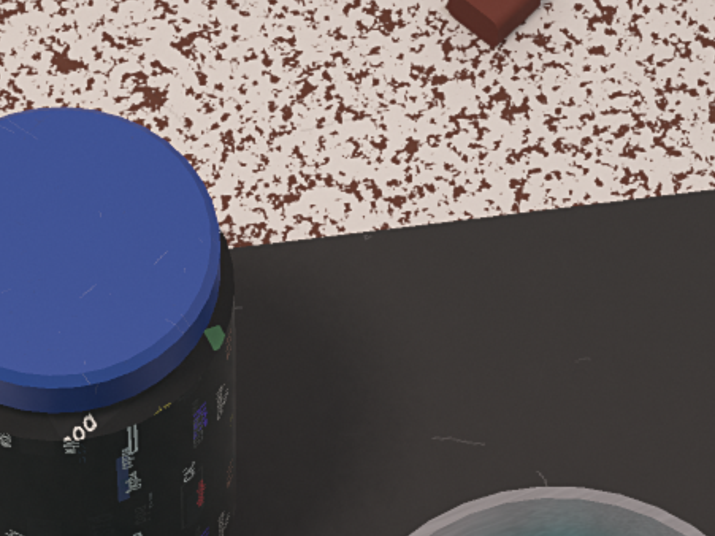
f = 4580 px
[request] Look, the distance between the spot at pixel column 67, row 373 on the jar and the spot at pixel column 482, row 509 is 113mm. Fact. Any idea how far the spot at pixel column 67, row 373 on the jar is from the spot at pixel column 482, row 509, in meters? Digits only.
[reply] 0.113
